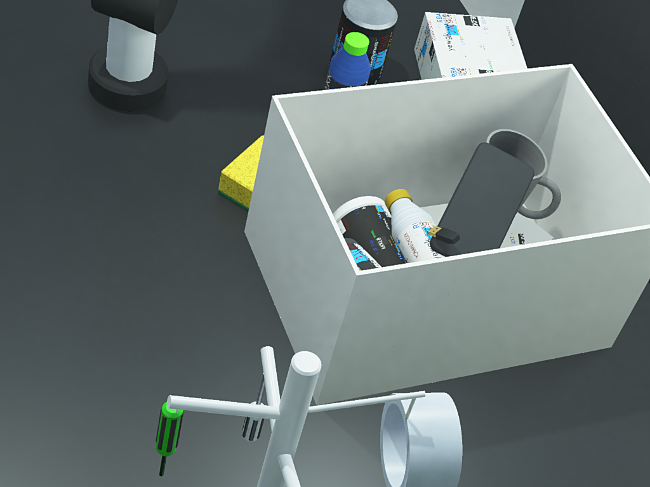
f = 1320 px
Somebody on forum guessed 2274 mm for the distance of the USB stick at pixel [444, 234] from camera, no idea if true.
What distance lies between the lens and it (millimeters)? 1429 mm
